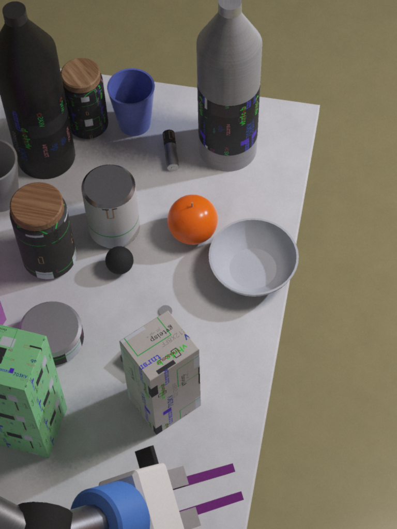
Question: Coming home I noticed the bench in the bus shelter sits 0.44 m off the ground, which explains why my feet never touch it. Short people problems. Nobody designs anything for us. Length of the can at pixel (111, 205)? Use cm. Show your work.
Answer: Depth ≈ 155.6 cm
Opposite edges: (104, 164), (118, 246)
Size in pixels = √((118 - 104)² + (246 - 164)²) = 83 px
Focal length ≈ 1110 px
Physical size = depth · size in pixels / focal length = 155.6 · 83 / 1110 = 11.6 cm
